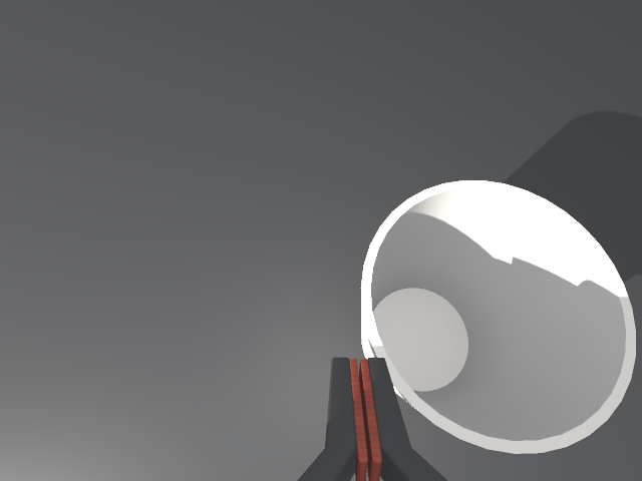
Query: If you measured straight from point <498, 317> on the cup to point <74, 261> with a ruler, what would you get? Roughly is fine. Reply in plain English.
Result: Measured in 3D, the distance from point <498, 317> on the cup to point <74, 261> is 9 inches.
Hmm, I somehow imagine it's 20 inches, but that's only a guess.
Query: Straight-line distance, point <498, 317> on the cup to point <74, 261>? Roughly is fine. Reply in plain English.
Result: Point <498, 317> on the cup and point <74, 261> are 9 inches apart.
